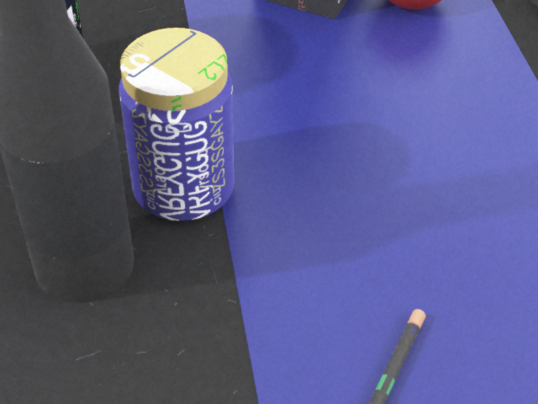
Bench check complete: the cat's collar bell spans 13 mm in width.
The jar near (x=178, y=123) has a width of 64 mm.
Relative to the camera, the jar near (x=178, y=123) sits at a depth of 524 mm.
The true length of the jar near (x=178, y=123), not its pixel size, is 118 mm.
